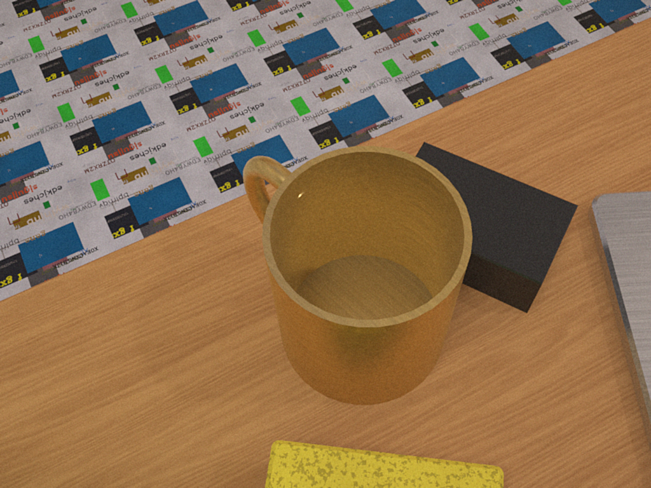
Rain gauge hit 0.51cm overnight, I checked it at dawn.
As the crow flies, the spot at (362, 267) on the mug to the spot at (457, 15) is 106cm.
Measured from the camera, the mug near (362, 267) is 38cm away.
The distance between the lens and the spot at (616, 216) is 39cm.
